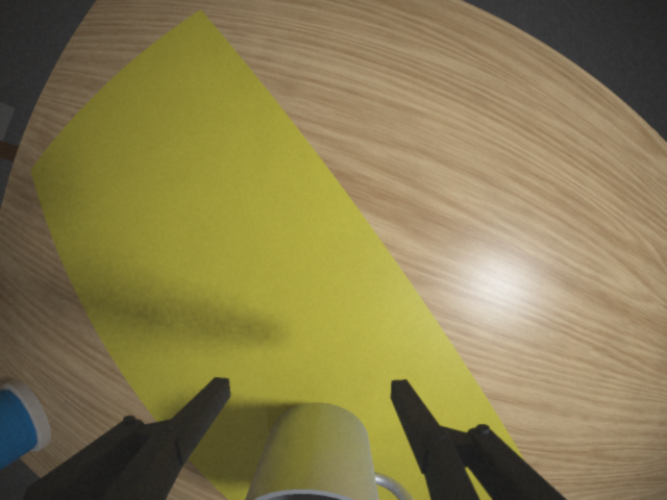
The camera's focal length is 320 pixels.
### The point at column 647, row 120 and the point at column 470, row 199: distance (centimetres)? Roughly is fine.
about 188 centimeters

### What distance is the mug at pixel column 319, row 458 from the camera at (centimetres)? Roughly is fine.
about 15 centimeters

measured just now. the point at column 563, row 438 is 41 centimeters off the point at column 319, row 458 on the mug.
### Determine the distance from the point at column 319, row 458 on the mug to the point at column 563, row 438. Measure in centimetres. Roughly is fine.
41 centimeters

